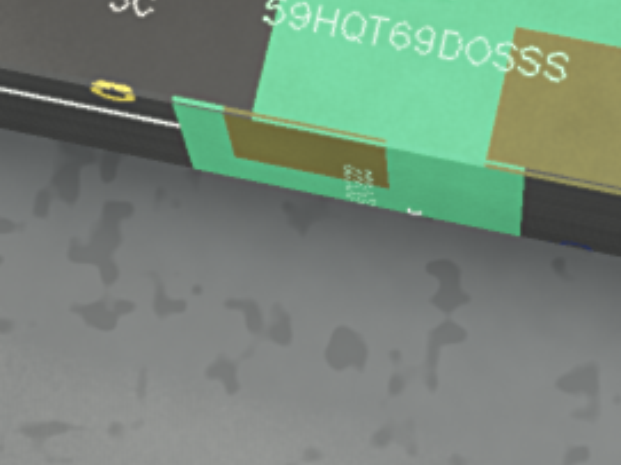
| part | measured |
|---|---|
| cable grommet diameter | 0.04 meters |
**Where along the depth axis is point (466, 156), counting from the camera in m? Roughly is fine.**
The depth is 0.4 meters.

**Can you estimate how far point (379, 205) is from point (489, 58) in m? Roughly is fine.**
It's about 0.04 meters.

